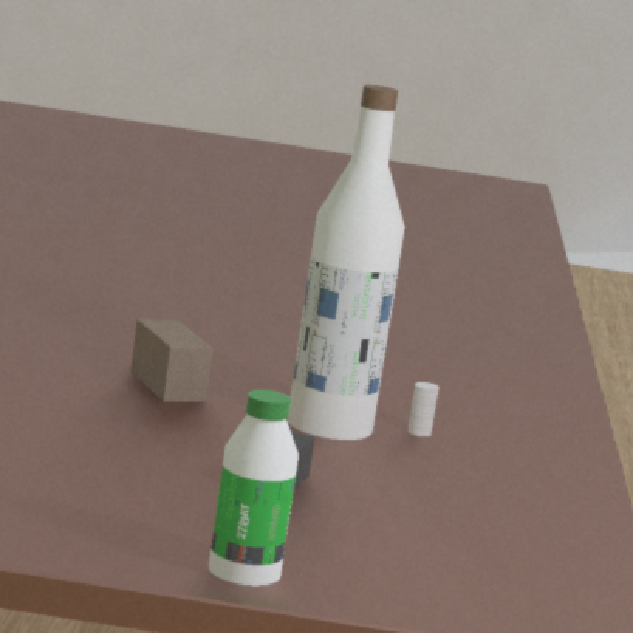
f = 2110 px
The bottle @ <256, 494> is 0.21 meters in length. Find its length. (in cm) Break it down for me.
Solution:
Real size = 21.0 cm, as given
So the length is 21.0 cm.
